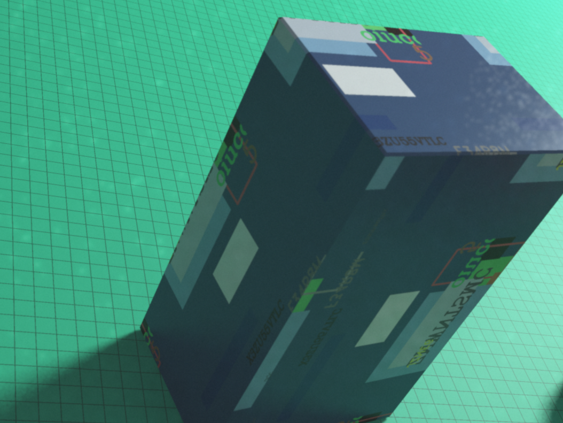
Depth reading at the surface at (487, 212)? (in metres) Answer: 0.295 metres.
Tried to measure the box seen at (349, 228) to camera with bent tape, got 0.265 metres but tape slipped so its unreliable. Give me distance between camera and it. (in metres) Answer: 0.263 metres.
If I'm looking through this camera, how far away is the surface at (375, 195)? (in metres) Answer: 0.256 metres.
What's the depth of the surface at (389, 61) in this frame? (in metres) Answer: 0.288 metres.
